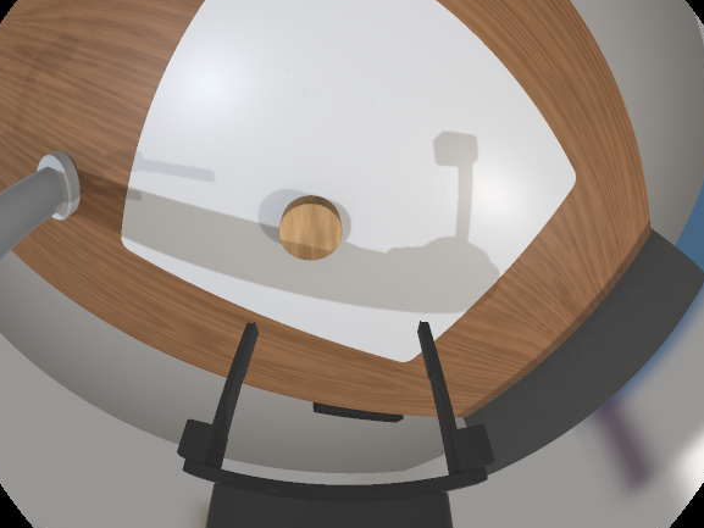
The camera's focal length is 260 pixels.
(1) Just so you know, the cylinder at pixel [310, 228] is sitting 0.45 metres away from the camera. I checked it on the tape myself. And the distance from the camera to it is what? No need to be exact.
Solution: 0.45 metres
